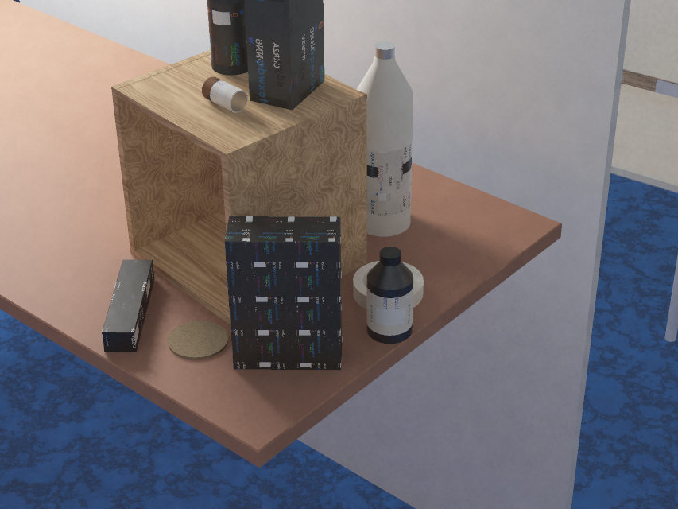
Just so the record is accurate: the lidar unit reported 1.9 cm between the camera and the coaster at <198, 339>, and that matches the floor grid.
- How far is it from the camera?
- I think there's been a mix-up: it looks like 1.91m, not 1.9 cm.
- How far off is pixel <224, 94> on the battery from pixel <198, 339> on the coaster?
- The distance is about 0.35m.
